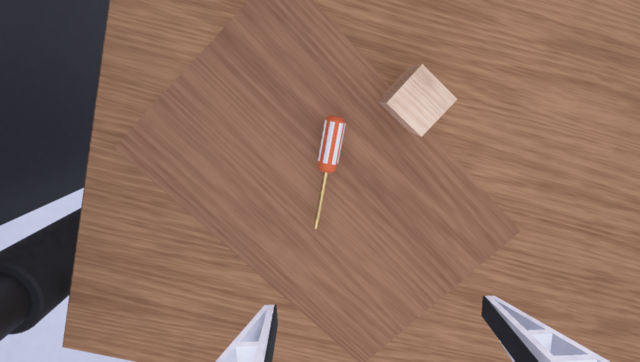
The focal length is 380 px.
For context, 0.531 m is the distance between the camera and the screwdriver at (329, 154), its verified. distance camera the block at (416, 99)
approximately 0.482 m

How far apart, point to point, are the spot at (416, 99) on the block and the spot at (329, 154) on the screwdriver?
approximately 0.136 m

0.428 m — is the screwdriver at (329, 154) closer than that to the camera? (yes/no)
no

